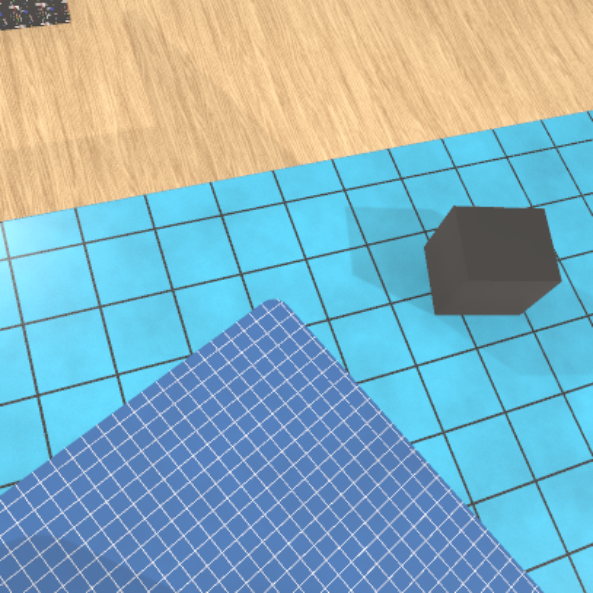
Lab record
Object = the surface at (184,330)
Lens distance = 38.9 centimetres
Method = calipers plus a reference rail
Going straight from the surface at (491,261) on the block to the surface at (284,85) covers 129.3 centimetres.
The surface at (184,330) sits 38.9 centimetres from the camera.
